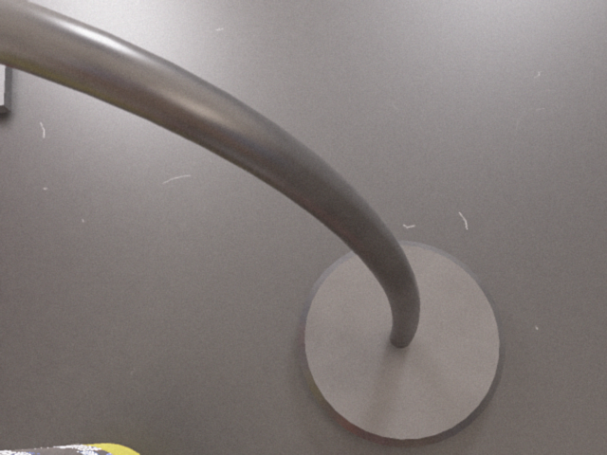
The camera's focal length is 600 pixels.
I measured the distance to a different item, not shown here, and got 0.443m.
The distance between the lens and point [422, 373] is 0.378m.
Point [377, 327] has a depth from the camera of 0.389m.
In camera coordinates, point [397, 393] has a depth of 0.376m.
